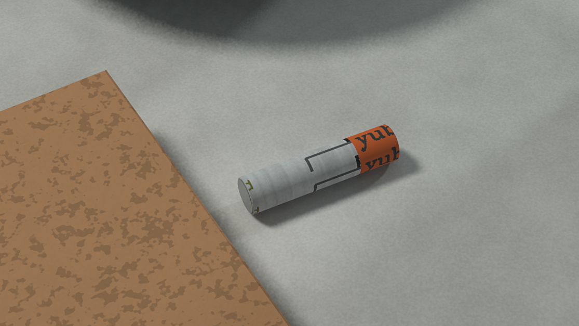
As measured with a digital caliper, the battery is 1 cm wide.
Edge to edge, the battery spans 1 cm.
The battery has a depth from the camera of 25.1 cm.
